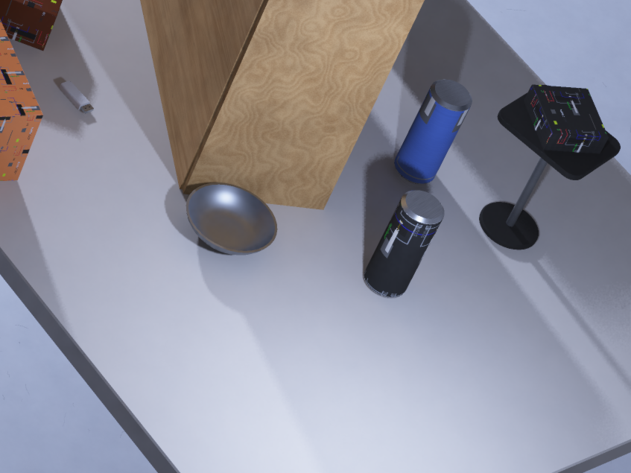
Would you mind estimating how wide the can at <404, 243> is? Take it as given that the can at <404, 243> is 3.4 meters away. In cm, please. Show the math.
Distance from the camera = 340.0 cm (your figure)
Endpoints: (384, 234), (424, 254)
Size in the image = sqrt((424 - 384)**2 + (254 - 234)**2) = 45 px
Focal length ~ 3390 px
Physical size = distance from the camera * size in the image / focal length = 340.0 * 45 / 3390 = 4.5 cm
